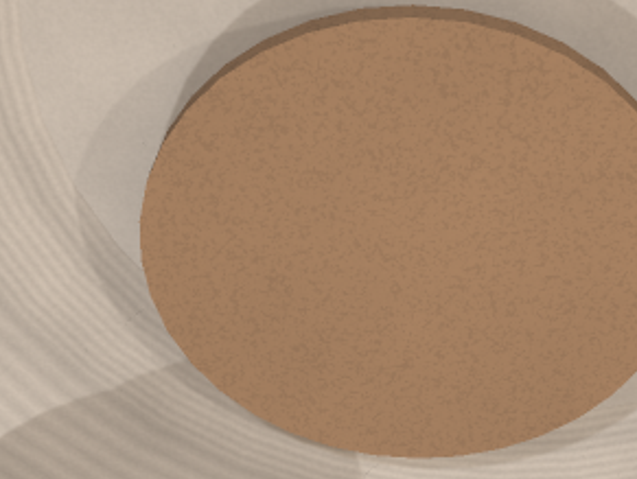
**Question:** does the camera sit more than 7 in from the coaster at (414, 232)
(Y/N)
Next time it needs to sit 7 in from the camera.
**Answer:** Y

